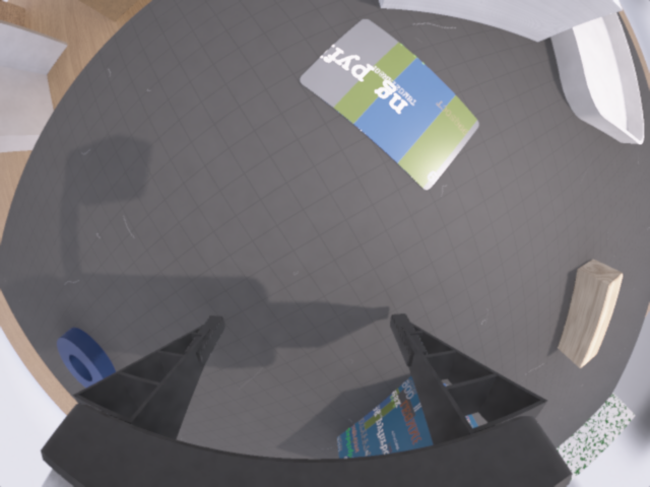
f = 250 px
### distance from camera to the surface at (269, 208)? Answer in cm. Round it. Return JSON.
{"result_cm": 12}

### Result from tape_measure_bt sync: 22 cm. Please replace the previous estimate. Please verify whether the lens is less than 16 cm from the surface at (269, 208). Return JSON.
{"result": false}

